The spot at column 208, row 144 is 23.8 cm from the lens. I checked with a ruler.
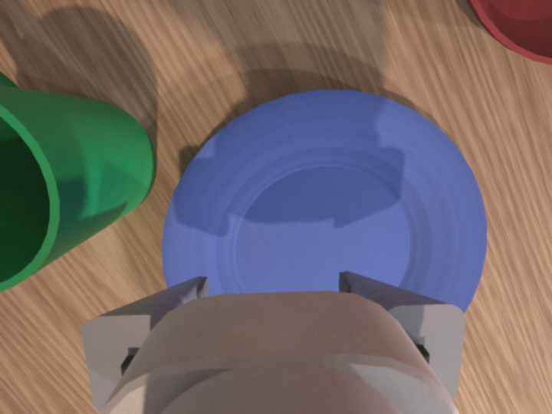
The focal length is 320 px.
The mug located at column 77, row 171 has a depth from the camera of 15.1 cm.
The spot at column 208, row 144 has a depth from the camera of 23.8 cm.
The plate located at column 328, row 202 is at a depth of 26.8 cm.
